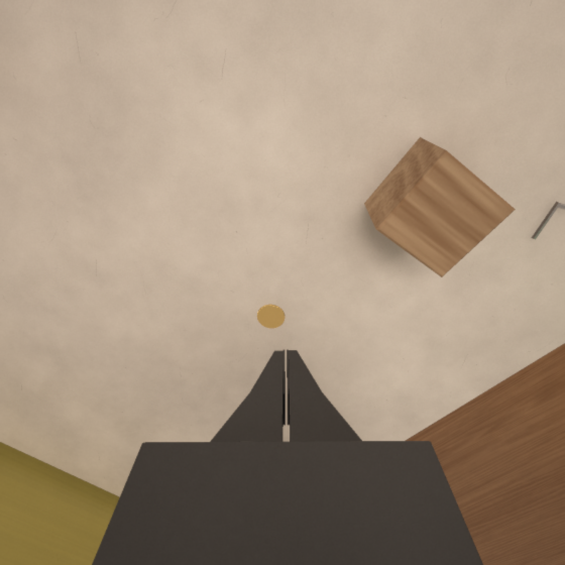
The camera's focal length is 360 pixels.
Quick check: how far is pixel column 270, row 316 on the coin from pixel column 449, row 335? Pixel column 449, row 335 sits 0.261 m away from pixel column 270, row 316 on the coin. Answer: 0.261 m.
